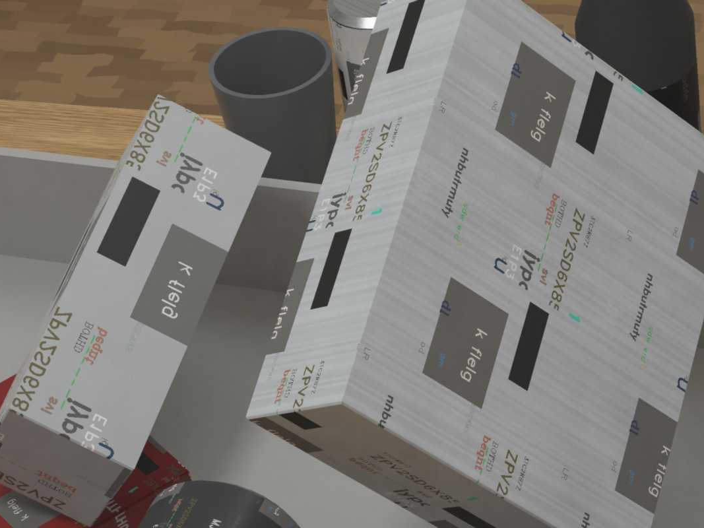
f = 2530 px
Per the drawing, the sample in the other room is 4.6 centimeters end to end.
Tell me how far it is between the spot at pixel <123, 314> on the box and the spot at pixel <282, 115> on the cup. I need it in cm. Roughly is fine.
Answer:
about 19 centimeters
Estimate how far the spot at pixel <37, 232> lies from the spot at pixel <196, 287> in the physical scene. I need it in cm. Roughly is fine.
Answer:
about 23 centimeters
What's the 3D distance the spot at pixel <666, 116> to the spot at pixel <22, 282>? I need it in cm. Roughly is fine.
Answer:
about 44 centimeters
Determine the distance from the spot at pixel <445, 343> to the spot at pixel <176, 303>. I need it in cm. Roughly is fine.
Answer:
about 22 centimeters
